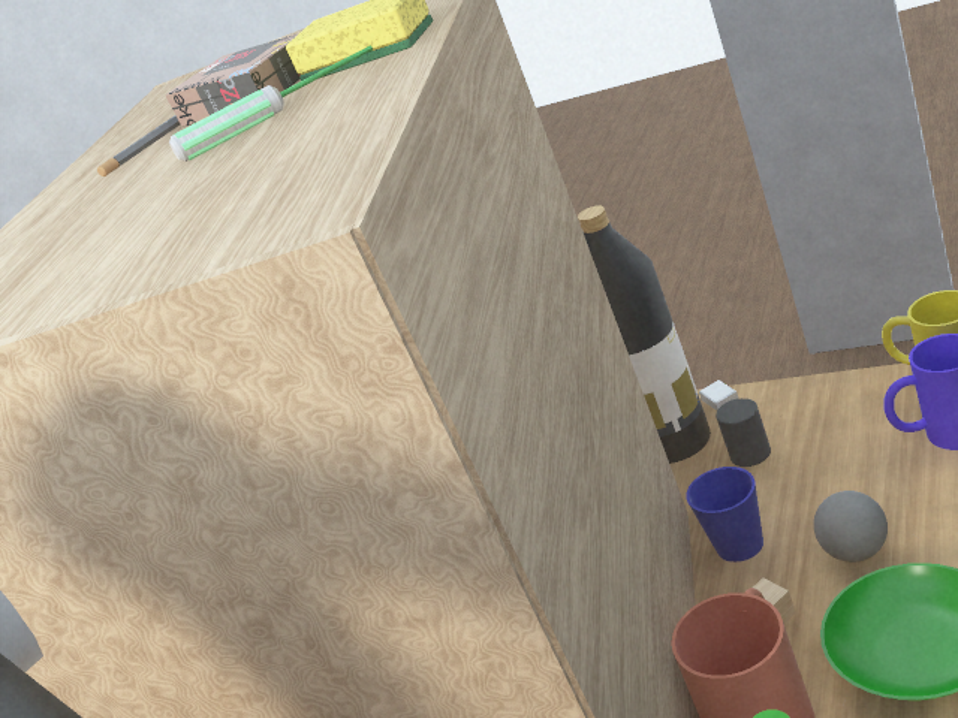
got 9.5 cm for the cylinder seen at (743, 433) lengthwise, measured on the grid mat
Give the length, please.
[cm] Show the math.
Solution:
Real size = 9.5 cm (your figure)
No estimate is needed, so the answer is 9.5 cm.
